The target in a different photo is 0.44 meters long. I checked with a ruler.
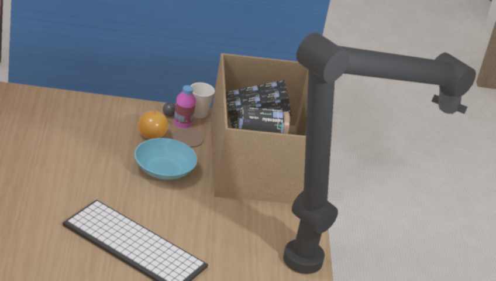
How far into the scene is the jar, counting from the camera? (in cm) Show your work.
Real span ≈ 13.9 cm
Edges: (237, 117), (289, 122)
Apparent span = √((289 − 237)² + (122 − 117)²) = 52 px
Focal length ≈ 1110 px
Depth = focal length × real span / apparent span = 1110 × 13.9 / 52 = 296.7 cm
